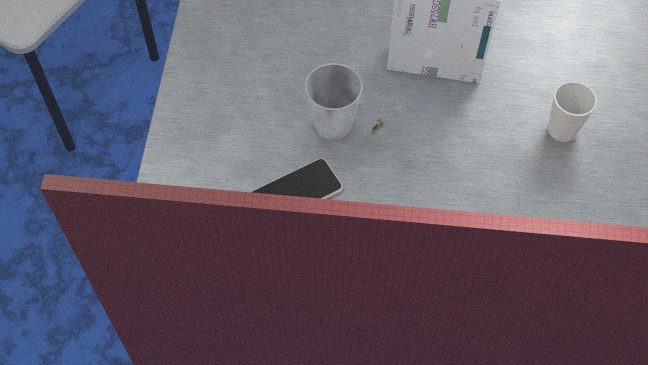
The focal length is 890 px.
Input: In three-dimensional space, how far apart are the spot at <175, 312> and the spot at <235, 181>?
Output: approximately 0.23 meters
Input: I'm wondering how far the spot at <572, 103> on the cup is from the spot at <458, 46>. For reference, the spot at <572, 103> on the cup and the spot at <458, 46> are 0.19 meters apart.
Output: 0.19 meters
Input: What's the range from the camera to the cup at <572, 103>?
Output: approximately 1.32 meters
